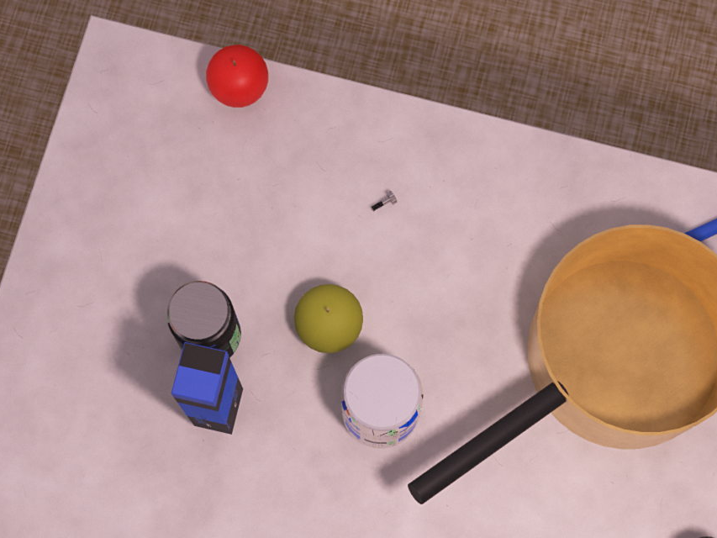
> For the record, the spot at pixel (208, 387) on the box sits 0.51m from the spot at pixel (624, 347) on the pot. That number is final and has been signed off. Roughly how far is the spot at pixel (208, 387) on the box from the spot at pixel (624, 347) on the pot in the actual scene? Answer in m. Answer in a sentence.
As the crow flies, the spot at pixel (208, 387) on the box to the spot at pixel (624, 347) on the pot is 0.51 m.
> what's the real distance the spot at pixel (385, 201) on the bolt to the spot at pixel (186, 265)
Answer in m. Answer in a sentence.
The segment joining the spot at pixel (385, 201) on the bolt and the spot at pixel (186, 265) has a length of 0.25 m.
